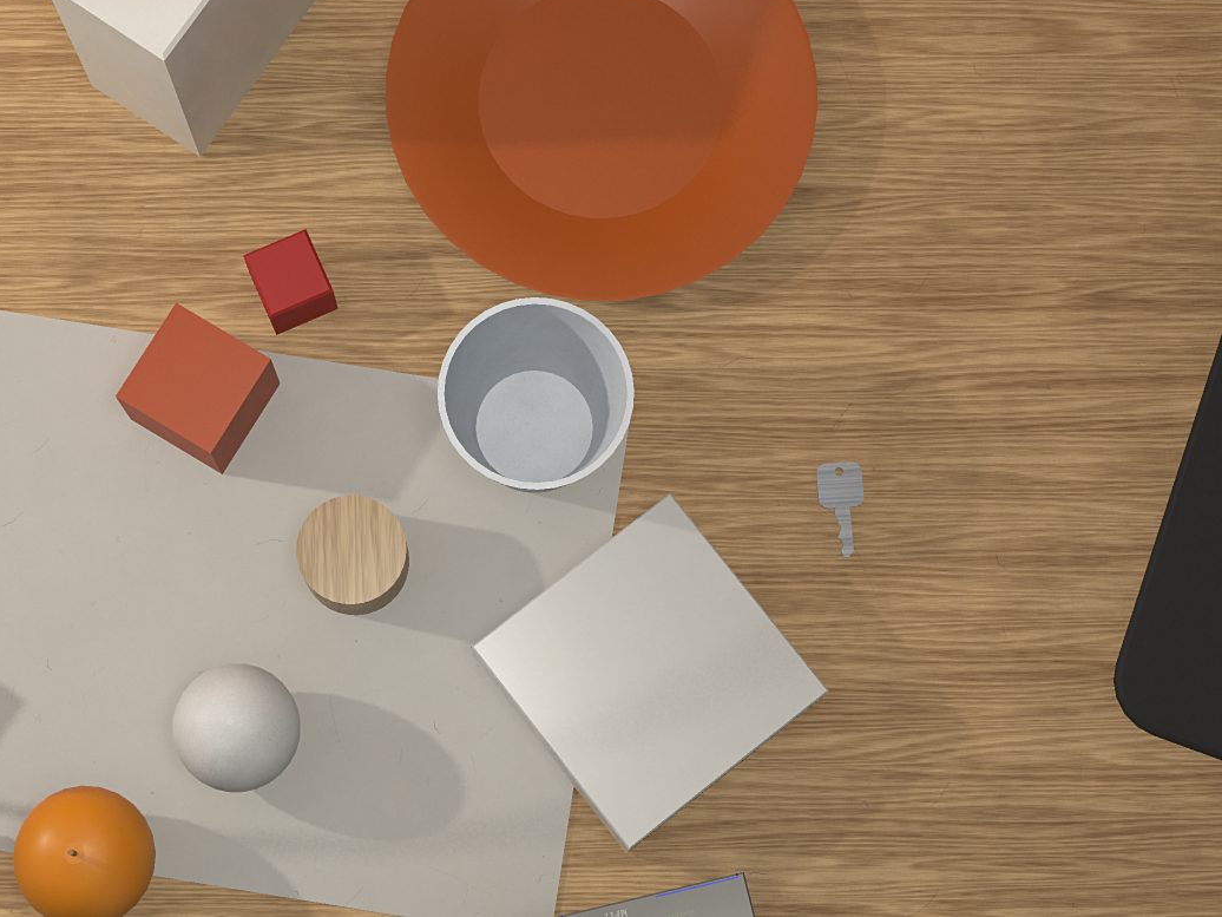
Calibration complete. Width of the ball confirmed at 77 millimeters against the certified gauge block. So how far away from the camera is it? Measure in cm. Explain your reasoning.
Actual span: about 7.7 cm (your figure)
Edges: (172, 727), (300, 727)
Span in pixels = 300 - 172 = 128 px
Focal length: about 2680 px
Depth = focal length * actual span / span in pixels = 2680 * 7.7 / 128 = 161.2 cm
